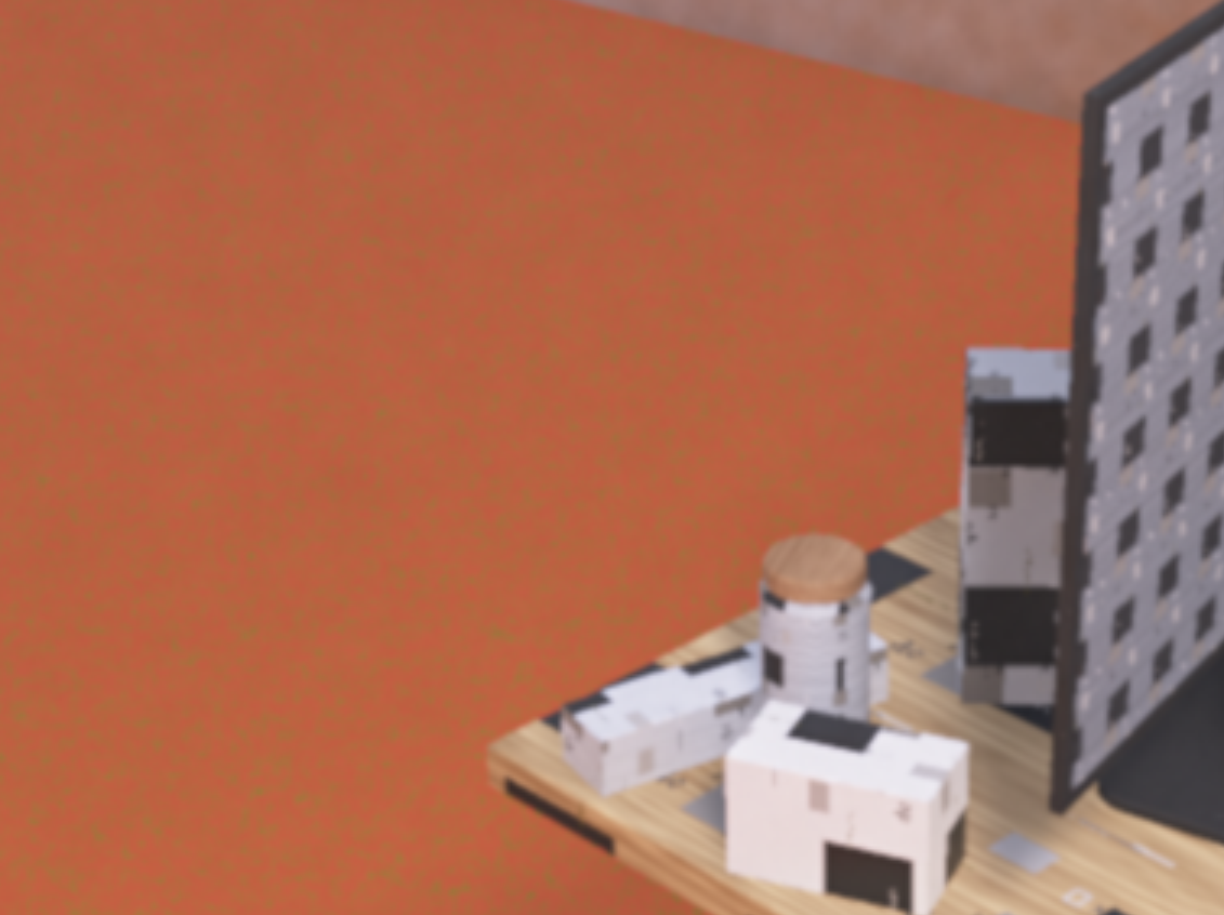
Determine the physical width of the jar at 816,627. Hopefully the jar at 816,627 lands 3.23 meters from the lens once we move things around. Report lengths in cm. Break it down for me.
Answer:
Distance from the camera ≈ 189.2 cm
Edges: (761, 629), (868, 629)
Size in the image = 868 − 761 = 107 px
Focal length ≈ 3390 px
Physical size = distance from the camera × size in the image / focal length = 189.2 × 107 / 3390 = 6.0 cm
